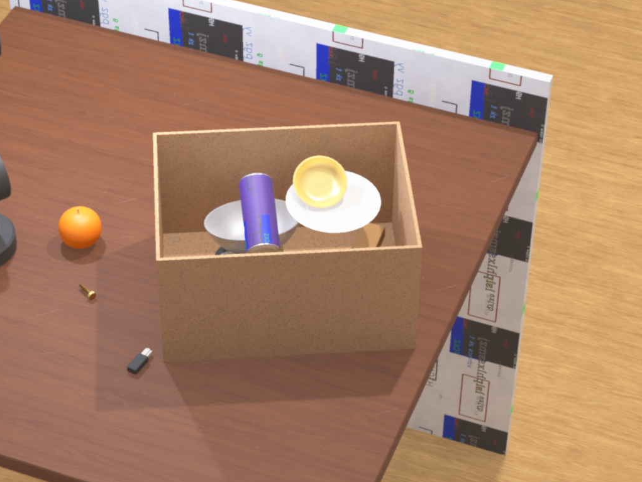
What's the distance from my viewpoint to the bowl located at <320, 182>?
299 cm, roughly.
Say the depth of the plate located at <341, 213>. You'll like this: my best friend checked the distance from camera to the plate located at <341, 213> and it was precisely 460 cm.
I'll go with the given 460 cm.
